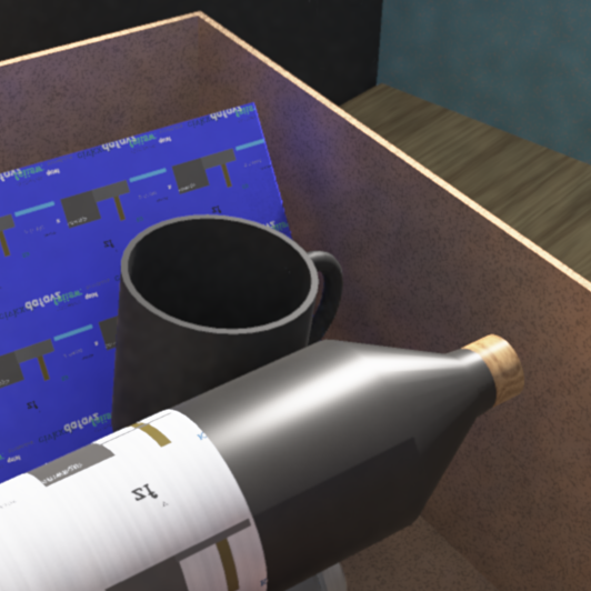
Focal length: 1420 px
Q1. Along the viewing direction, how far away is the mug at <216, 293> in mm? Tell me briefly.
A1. The camera is separated from the mug at <216, 293> by 710 mm.

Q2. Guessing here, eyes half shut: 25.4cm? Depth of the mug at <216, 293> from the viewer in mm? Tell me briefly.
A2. The mug at <216, 293> is at a depth of 710 mm.

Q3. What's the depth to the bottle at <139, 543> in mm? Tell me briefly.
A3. The range from the camera to the bottle at <139, 543> is 519 mm.

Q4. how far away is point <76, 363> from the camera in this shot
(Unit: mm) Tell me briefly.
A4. The distance from the camera to point <76, 363> is 714 mm.

